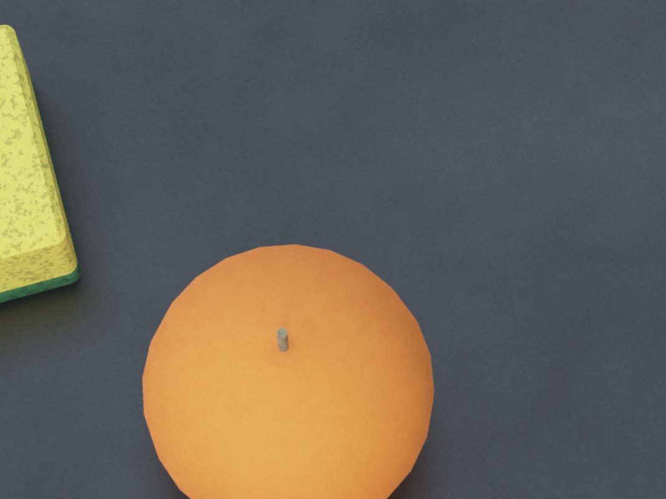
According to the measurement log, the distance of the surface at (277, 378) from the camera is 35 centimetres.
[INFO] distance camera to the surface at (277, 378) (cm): 35
